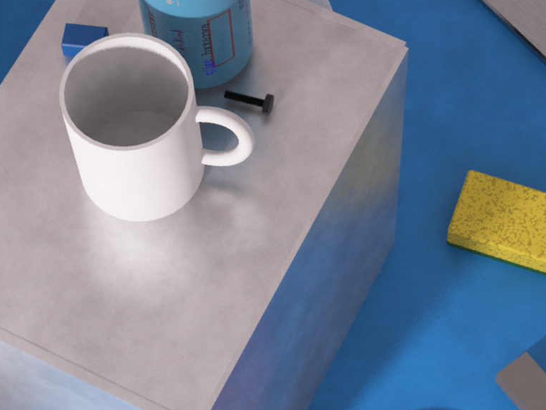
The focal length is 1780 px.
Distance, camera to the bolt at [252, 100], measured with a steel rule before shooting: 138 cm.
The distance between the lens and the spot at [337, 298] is 158 cm.
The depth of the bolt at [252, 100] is 138 cm.
